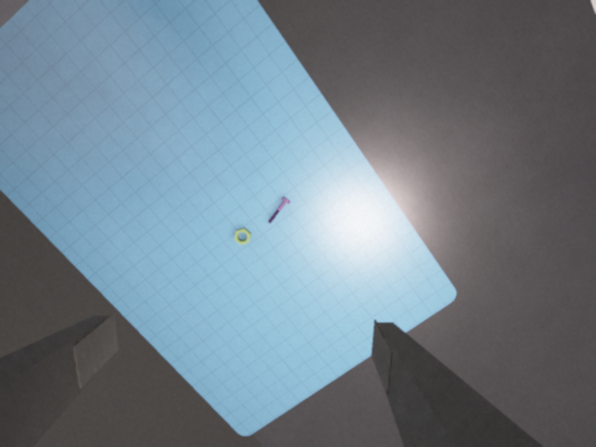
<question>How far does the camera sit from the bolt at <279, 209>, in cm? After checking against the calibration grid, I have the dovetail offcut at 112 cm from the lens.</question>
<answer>35.6 centimeters</answer>
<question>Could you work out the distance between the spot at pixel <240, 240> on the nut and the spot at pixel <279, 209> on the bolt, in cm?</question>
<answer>6.6 centimeters</answer>
